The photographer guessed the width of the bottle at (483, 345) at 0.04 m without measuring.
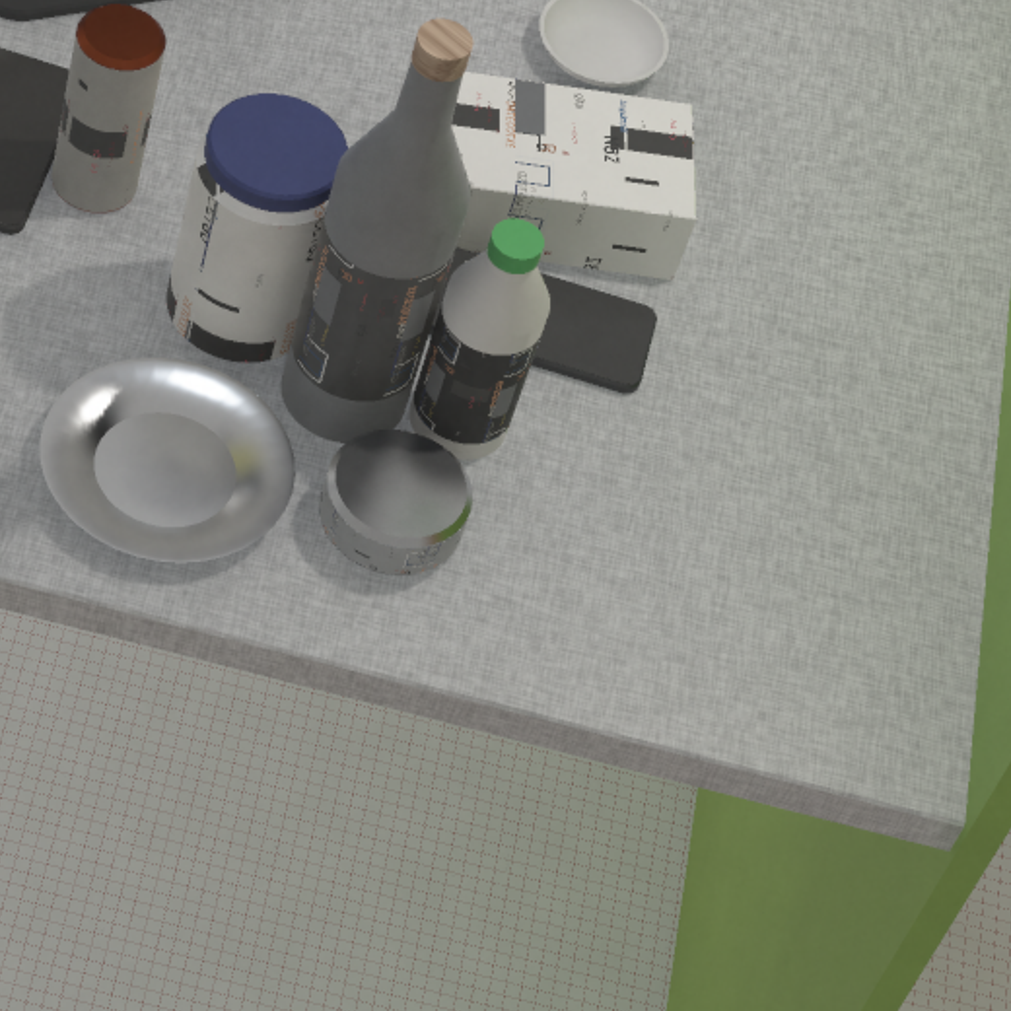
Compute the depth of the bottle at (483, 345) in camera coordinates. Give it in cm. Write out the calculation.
Actual size: about 5.7 cm
Edge pixels: (437, 320), (533, 353)
Apparent size = sqrt((533 - 437)^2 + (353 - 320)^2) = 102 px
Focal length: about 3590 px
Depth = focal length * actual size / apparent size = 3590 * 5.7 / 102 = 200.6 cm
